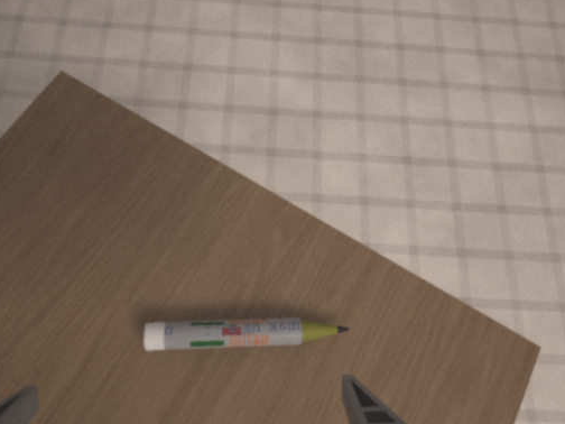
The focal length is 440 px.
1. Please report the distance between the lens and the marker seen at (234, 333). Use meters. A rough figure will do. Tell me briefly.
The depth is 0.24m.
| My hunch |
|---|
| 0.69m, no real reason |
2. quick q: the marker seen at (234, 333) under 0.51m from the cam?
Yes.
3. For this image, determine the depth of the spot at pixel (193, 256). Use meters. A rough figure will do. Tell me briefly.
The spot at pixel (193, 256) sits about 0.26m away.
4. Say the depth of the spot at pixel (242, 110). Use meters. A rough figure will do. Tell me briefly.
0.3m or so.
